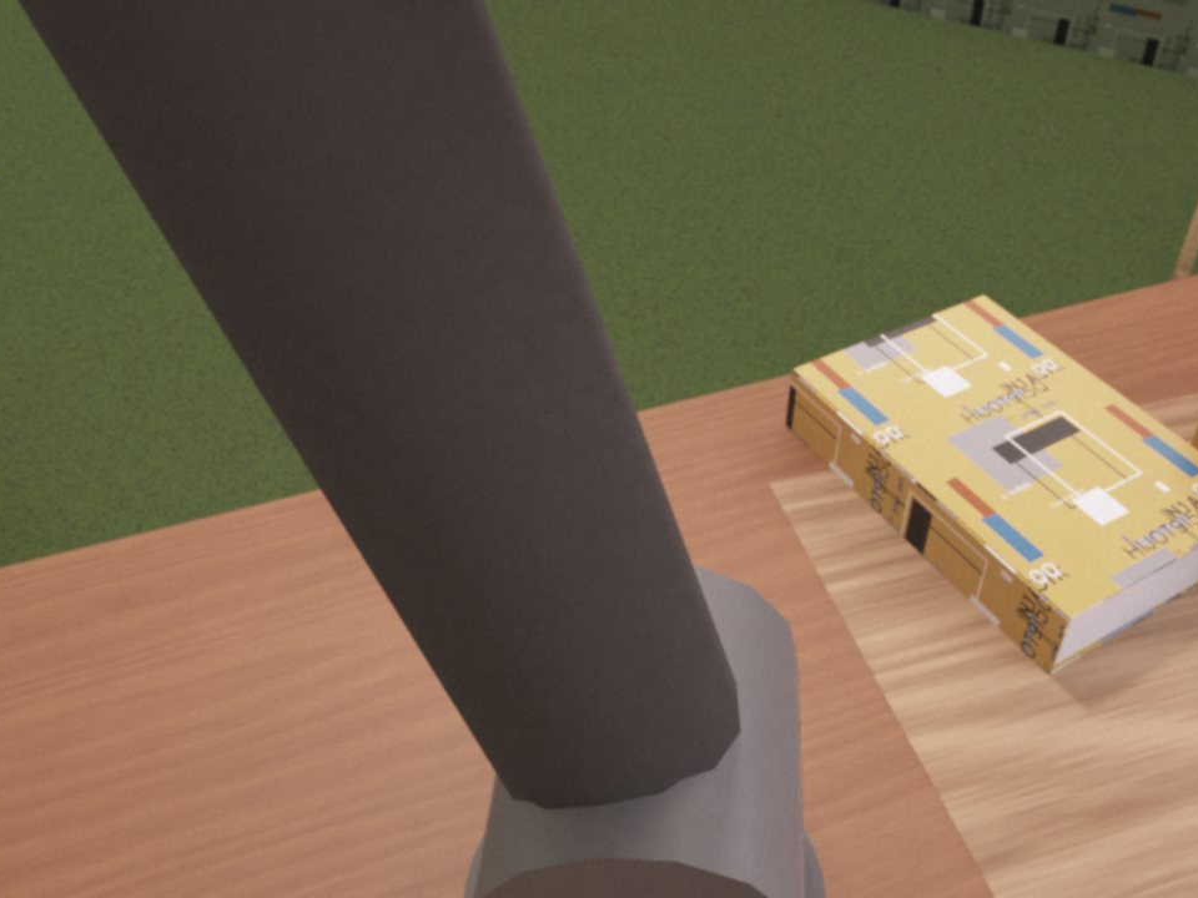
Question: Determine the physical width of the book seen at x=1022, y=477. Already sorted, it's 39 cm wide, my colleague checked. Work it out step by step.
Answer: True span: about 39.0 cm, as given
So the width is 39.0 cm.
